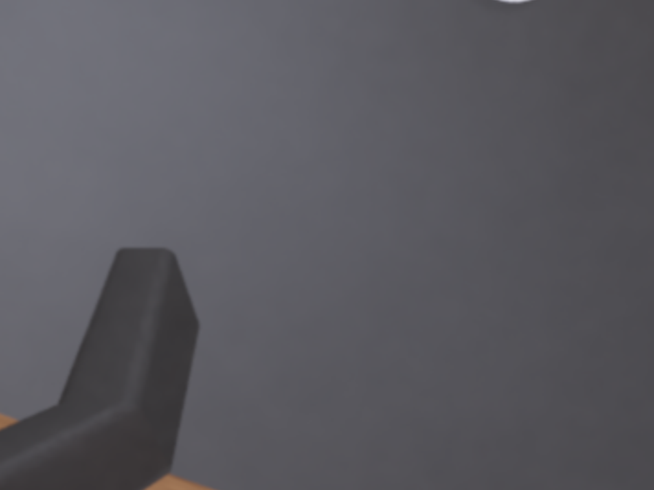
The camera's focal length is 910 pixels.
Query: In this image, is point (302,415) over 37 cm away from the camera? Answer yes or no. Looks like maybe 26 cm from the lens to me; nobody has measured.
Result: No.
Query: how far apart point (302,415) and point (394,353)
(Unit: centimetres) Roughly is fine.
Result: About 4 cm.
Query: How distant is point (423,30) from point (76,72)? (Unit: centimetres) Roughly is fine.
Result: About 9 cm.
